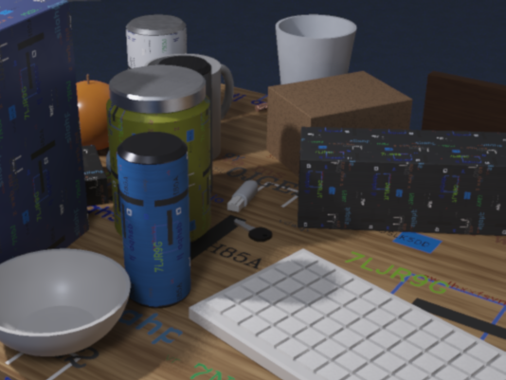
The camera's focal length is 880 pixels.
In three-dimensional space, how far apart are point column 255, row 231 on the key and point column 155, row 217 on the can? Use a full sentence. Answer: From point column 255, row 231 on the key to point column 155, row 217 on the can it is 16.7cm.
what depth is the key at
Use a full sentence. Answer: Relative to the camera, the key sits at a depth of 80.5cm.
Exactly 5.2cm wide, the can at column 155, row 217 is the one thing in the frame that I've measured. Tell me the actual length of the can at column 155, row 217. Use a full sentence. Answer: The span of the can at column 155, row 217 along its longest direction is 14.1cm.
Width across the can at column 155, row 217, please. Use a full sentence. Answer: The width across the can at column 155, row 217 works out to 5.2cm.
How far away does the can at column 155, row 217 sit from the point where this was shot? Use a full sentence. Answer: The range from the camera to the can at column 155, row 217 is 66.7cm.
